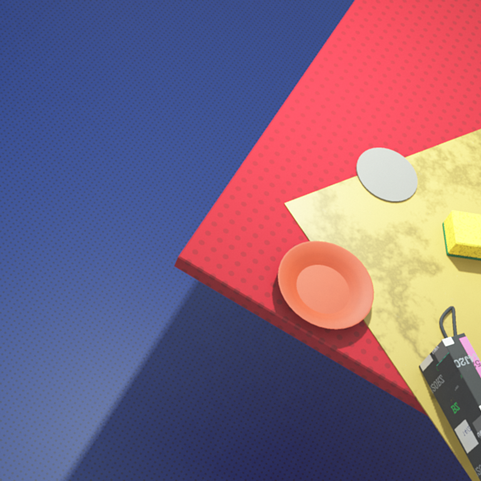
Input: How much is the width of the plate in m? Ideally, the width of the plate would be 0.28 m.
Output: 0.14
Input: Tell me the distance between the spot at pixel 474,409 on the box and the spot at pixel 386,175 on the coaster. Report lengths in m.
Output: 0.42
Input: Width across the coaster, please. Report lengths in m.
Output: 0.1
